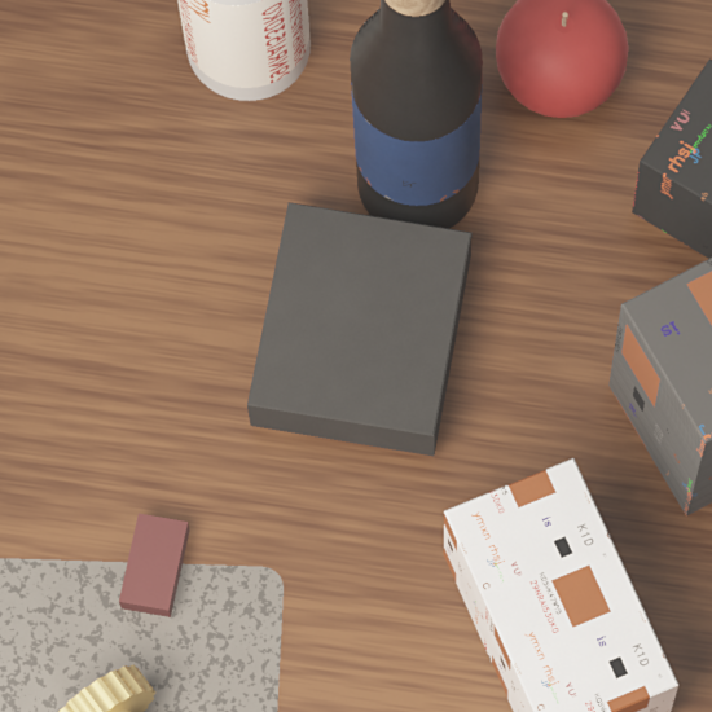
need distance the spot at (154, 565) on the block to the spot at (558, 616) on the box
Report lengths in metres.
approx. 0.2 metres
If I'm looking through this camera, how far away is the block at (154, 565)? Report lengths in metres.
approx. 1.49 metres
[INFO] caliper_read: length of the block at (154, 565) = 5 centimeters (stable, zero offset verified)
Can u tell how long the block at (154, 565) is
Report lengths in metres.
0.05 metres
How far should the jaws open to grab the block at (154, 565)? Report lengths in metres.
approx. 0.03 metres
